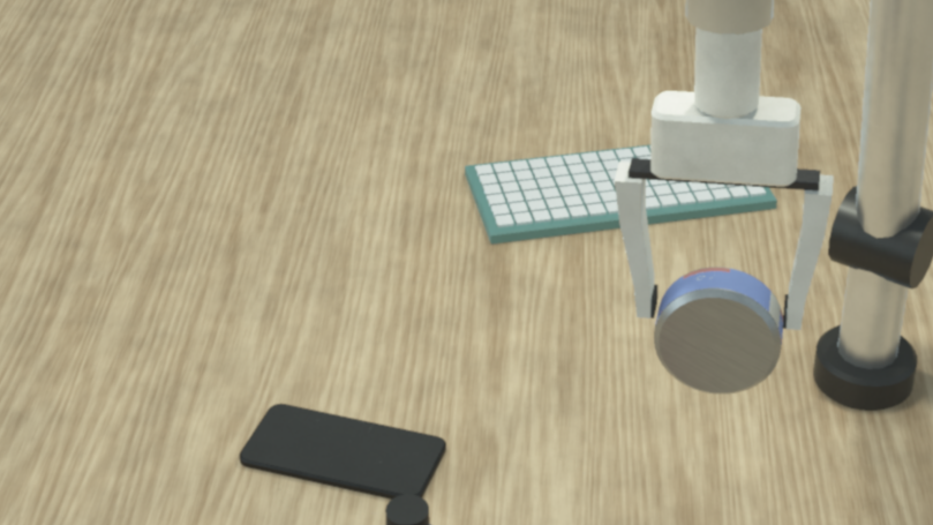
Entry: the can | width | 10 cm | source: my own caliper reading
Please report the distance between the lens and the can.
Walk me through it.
Real size ~ 10.0 cm, as given
Endpoints: (657, 320), (781, 340)
Size in the image = sqrt((781 - 657)**2 + (340 - 320)**2) = 126 px
Focal length ~ 1700 px
Depth = focal length * real size / size in the image = 1700 * 10.0 / 126 = 134.9 cm
